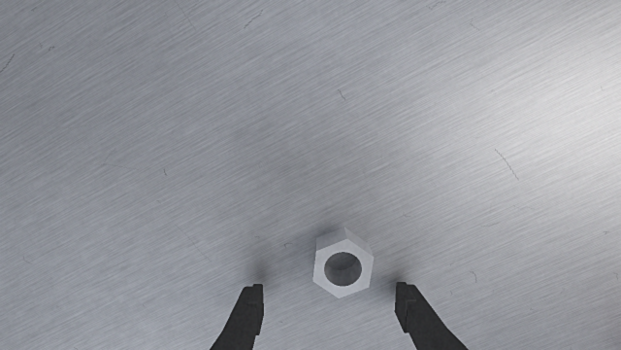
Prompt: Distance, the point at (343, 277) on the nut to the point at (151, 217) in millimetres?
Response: Approx. 97 mm.

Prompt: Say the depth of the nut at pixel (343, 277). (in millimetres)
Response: Approx. 133 mm.

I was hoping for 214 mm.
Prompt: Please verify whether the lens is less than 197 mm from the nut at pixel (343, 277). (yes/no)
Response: Yes.

